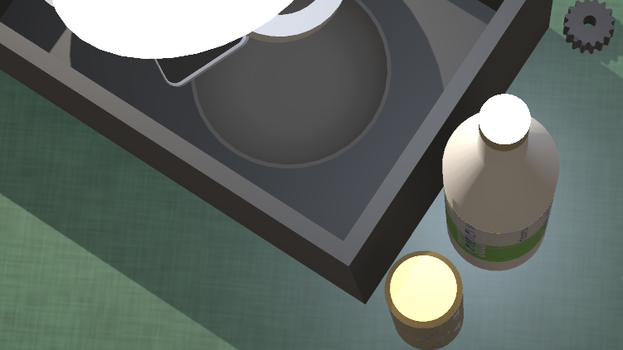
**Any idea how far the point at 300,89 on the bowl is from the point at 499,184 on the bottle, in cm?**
29

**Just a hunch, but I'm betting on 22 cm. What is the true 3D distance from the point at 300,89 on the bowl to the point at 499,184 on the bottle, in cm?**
29

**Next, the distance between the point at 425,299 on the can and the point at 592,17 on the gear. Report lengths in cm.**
29

